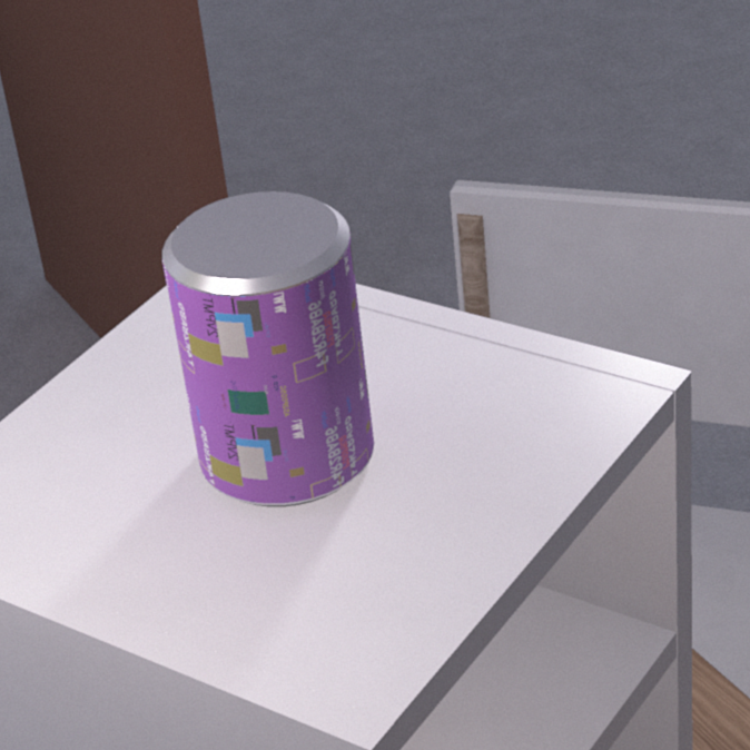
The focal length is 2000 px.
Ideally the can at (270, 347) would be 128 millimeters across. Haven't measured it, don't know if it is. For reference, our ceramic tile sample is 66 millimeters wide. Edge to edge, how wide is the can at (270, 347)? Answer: 72 millimeters
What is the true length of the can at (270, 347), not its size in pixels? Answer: 126 millimeters
